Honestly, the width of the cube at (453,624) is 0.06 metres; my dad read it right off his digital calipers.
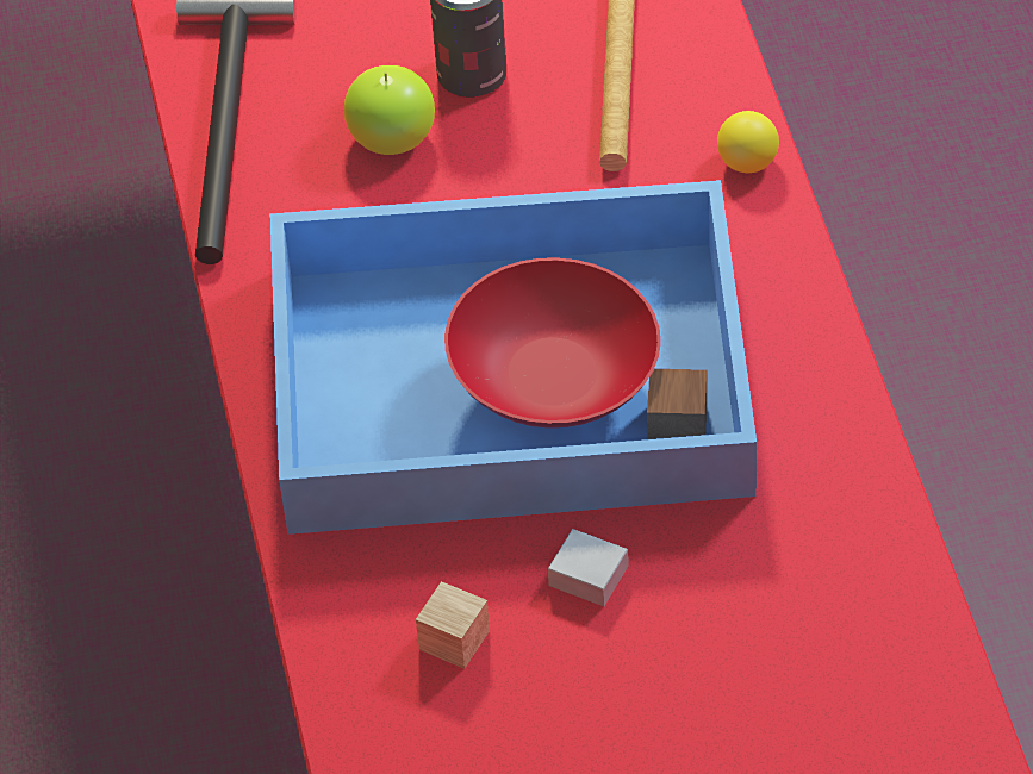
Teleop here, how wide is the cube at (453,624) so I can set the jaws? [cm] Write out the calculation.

Actual size = 6.0 cm (as stated)
No estimate is needed, so the answer is 6.0 cm.
